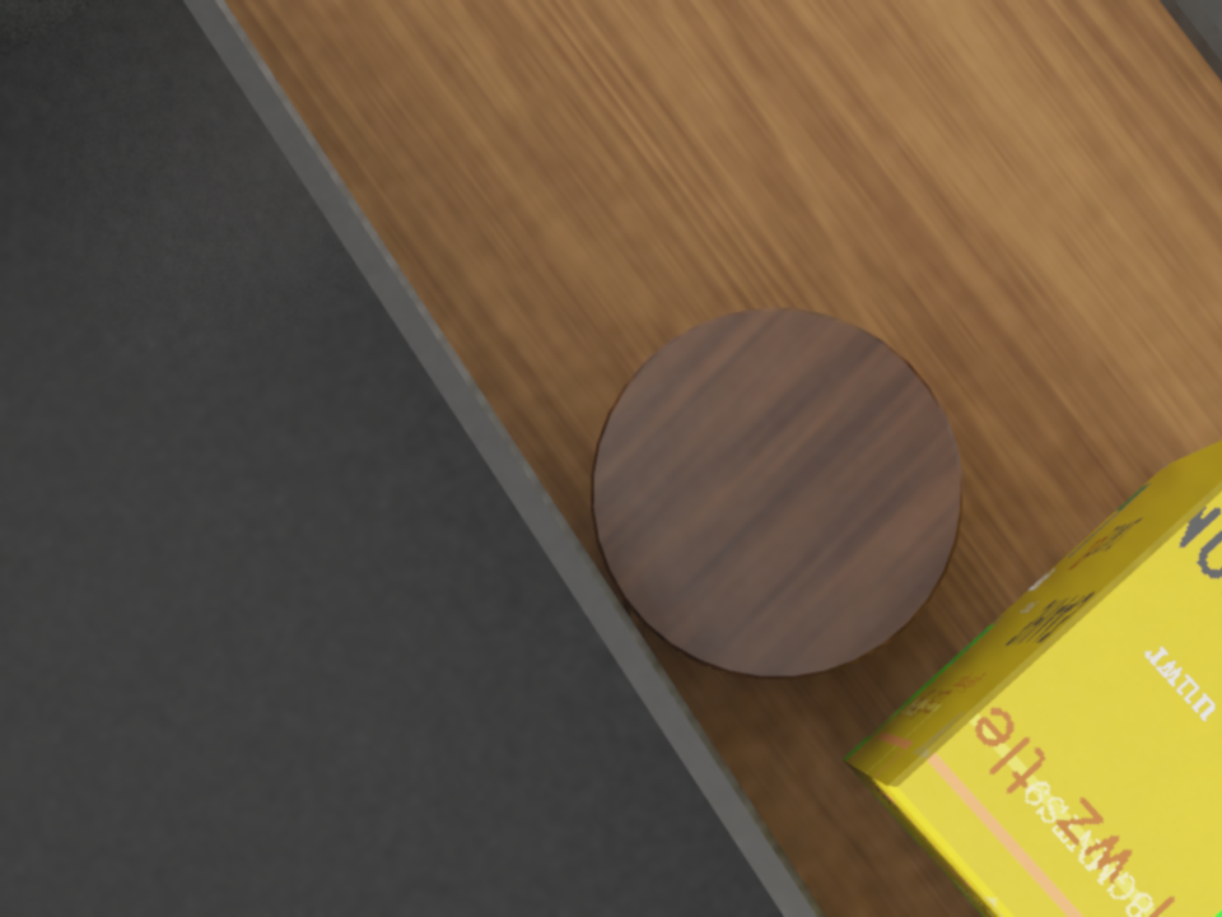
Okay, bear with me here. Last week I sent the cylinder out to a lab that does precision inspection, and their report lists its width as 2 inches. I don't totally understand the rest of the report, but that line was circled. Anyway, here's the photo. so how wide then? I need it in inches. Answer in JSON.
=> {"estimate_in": 2}
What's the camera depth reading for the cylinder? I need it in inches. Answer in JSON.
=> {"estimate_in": 14.1}
